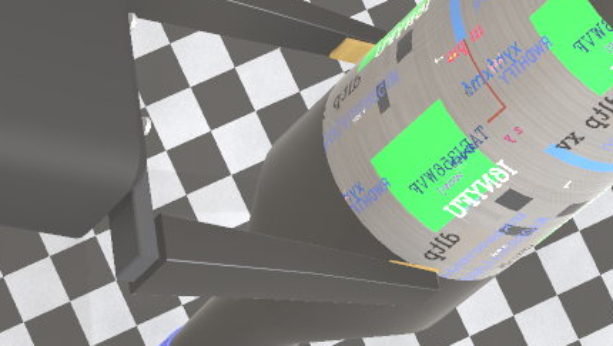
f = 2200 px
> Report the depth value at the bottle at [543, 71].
Estimated at 57.9 cm.
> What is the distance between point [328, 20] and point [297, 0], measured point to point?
They're about 1.2 cm apart.
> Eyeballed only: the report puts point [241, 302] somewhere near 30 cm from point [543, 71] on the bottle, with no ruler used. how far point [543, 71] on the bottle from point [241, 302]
About 16.9 cm.
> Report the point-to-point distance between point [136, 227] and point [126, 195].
I get 1.2 cm.
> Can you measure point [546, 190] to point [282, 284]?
Around 7.7 cm.
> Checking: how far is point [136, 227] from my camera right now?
Approximately 58 cm.
